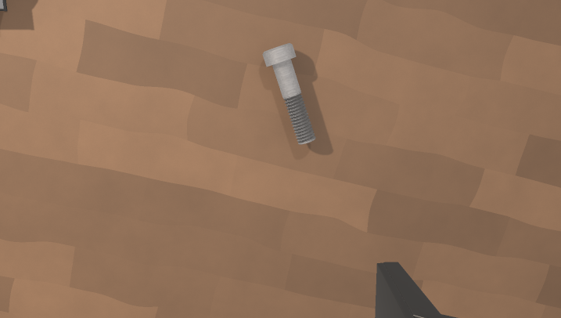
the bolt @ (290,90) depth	0.303 metres
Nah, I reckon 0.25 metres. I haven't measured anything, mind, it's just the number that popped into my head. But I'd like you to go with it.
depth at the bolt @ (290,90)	0.303 metres
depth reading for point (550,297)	0.386 metres
